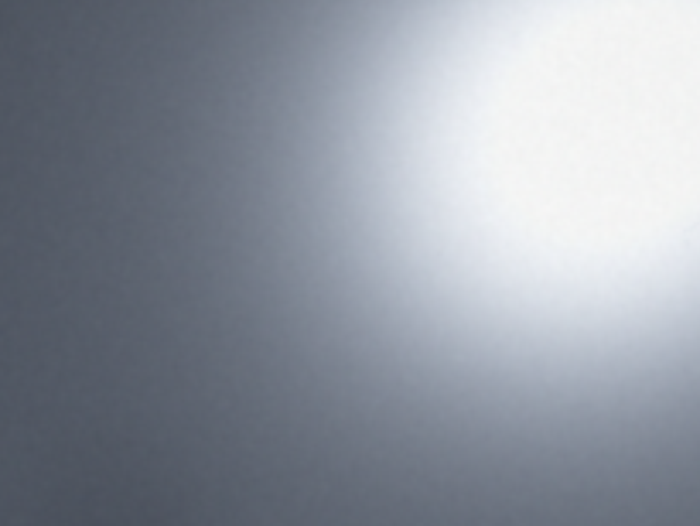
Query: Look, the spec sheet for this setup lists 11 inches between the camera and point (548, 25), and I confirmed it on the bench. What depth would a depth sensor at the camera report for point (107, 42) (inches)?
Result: ~10.2 inches.
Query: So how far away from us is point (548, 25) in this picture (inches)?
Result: 11 inches.
